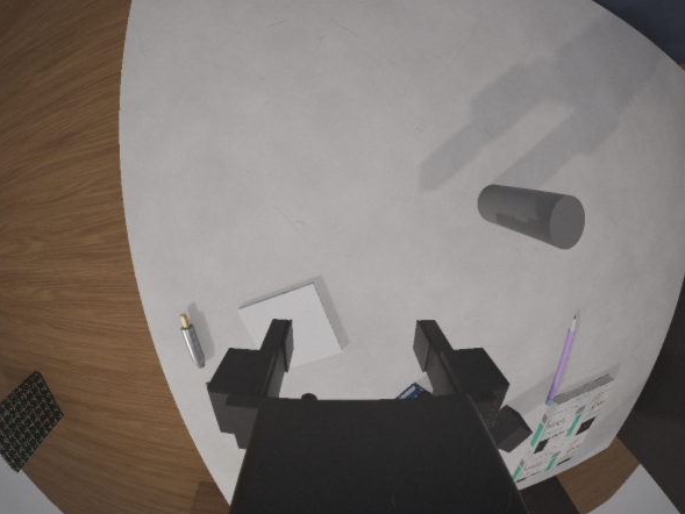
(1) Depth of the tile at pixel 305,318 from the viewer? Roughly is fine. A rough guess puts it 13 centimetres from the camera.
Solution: 21 centimetres
